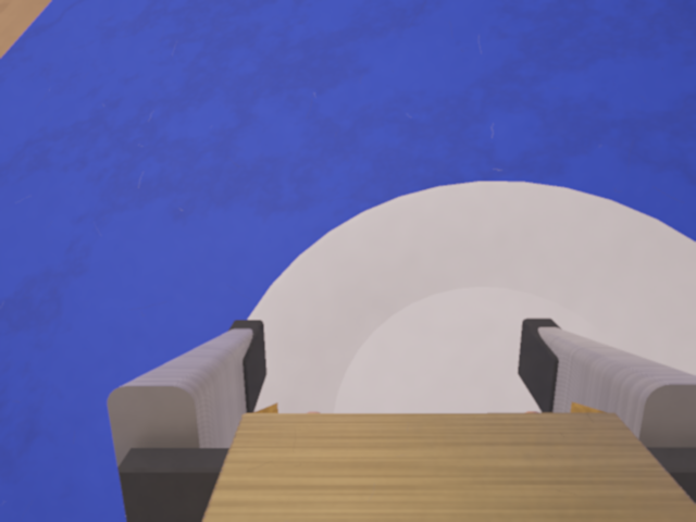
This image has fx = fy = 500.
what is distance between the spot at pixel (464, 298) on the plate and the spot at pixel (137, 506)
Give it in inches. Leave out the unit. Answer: 6.2
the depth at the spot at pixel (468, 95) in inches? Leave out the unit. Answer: 11
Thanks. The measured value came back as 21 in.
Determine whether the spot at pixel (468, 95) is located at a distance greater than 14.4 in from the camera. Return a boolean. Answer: True
